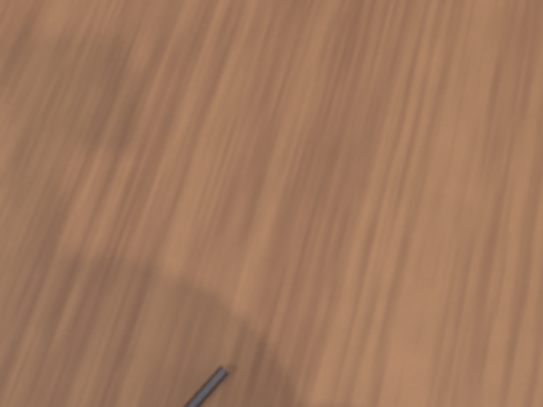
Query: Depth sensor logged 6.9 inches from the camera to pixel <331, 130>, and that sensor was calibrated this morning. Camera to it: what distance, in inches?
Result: 6.9 inches
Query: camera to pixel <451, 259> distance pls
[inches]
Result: 6.5 inches
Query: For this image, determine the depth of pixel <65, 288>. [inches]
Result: 6.2 inches
